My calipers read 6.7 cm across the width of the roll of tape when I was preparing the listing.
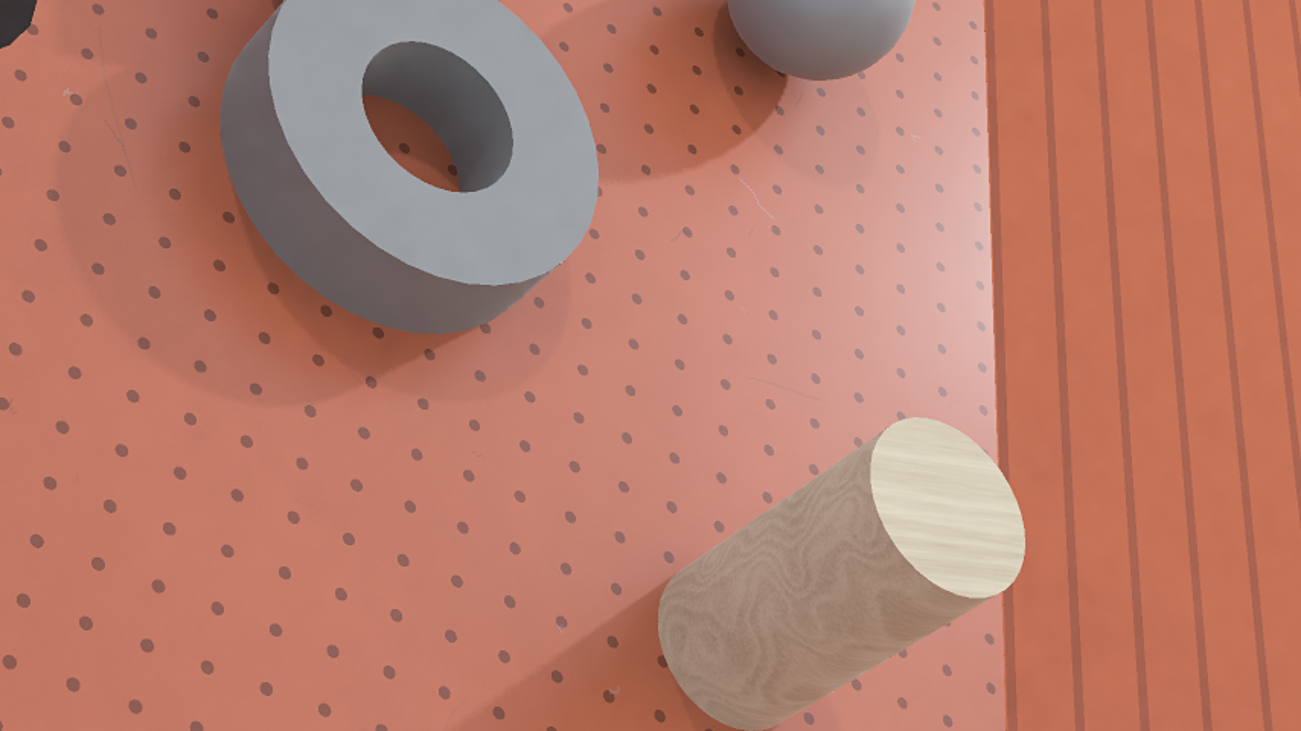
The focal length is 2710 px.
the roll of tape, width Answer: 6.7 cm
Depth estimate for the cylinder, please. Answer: 44.4 cm
